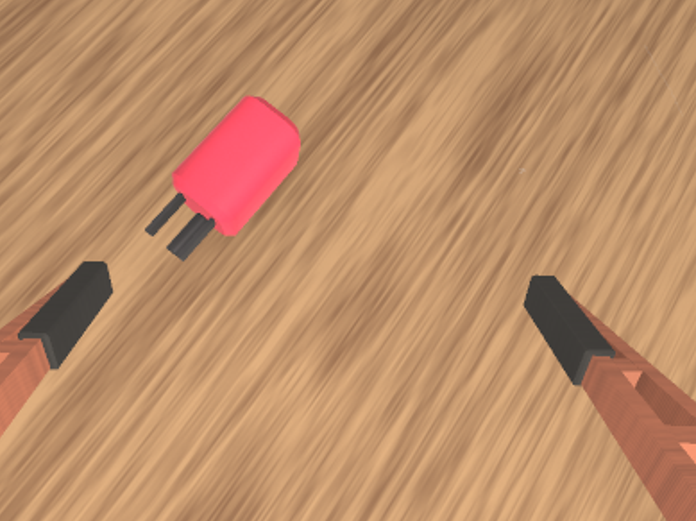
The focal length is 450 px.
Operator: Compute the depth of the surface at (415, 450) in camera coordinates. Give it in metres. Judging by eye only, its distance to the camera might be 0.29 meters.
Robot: Approx. 0.164 meters.
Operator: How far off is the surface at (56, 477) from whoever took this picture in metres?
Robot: Approx. 0.142 meters.
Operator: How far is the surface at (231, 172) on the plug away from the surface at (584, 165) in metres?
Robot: Approx. 0.148 meters.
